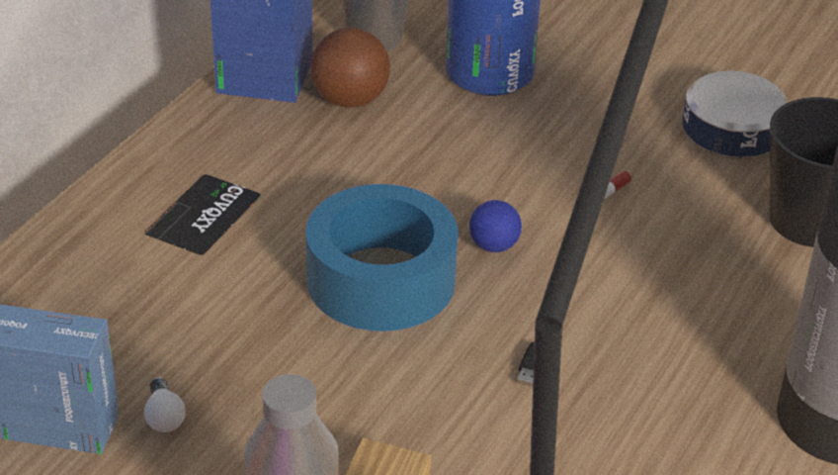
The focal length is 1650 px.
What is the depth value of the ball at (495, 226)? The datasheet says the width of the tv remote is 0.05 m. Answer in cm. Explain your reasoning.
Actual size ~ 3.9 cm
Edges: (469, 226), (521, 226)
Apparent size = 521 - 469 = 52 px
Distance = focal length * actual size / apparent size = 1650 * 3.9 / 52 = 123.8 cm
